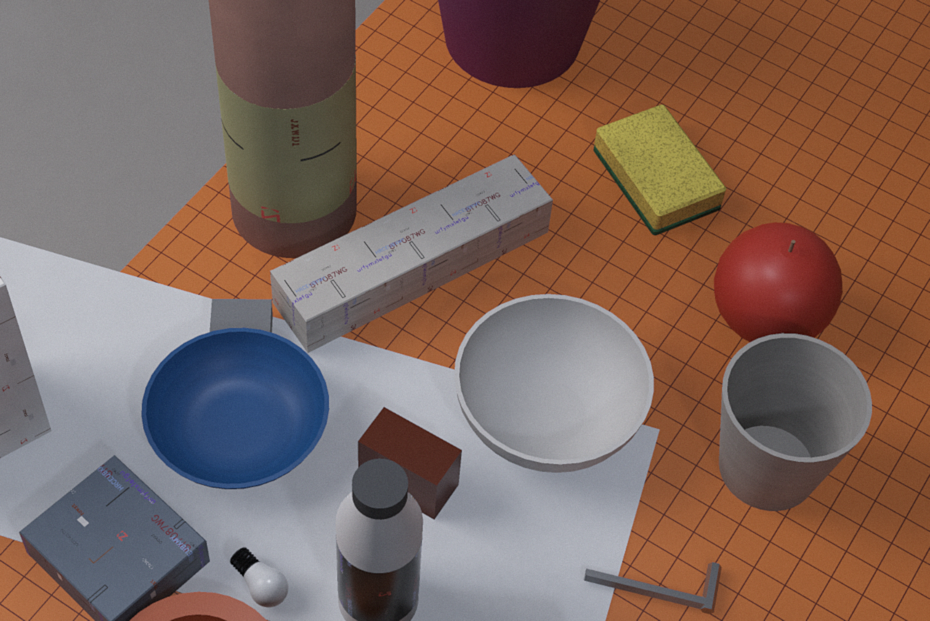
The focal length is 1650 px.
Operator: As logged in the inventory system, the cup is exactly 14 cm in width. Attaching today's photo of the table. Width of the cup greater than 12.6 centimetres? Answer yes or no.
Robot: Yes.
